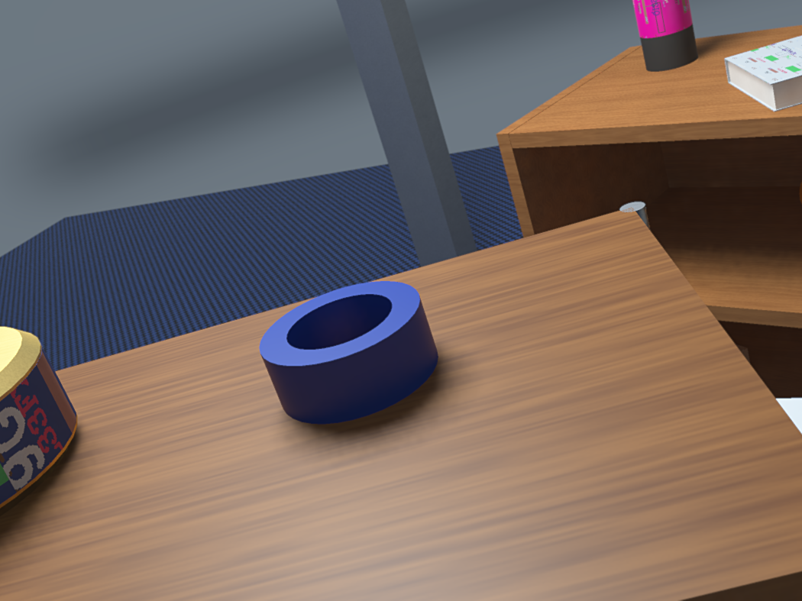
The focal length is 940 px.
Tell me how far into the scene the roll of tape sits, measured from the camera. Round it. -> It's about 25 cm away.
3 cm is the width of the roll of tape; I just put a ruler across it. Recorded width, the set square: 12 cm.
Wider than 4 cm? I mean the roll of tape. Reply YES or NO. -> NO
